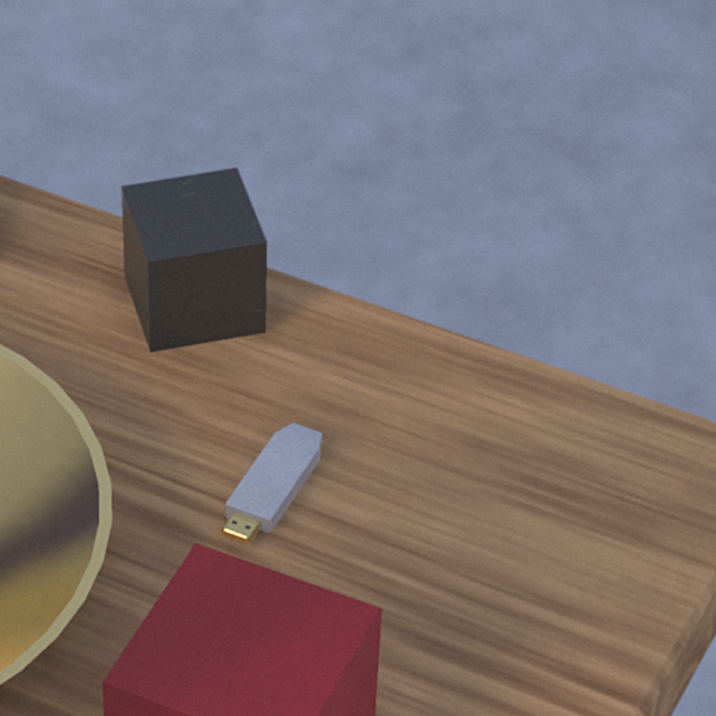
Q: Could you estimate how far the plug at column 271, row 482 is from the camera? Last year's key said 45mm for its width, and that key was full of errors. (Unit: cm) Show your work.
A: Real size ≈ 1.4 cm
Edge pixels: (250, 469), (293, 498)
Apparent size = √((293 - 250)² + (498 - 469)²) = 52 px
Focal length ≈ 2700 px
Depth = focal length · real size / apparent size = 2700 · 1.4 / 52 = 72.7 cm
